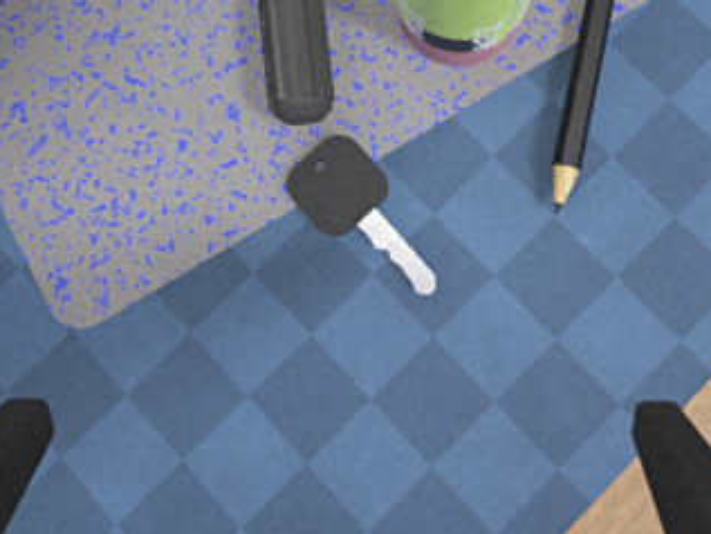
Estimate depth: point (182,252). roughly 22.2 centimetres
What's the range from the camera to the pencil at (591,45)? roughly 19.9 centimetres
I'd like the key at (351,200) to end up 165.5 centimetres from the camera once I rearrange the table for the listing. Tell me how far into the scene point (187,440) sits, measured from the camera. roughly 22.4 centimetres
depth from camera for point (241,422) roughly 22.2 centimetres
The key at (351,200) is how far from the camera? roughly 21.3 centimetres
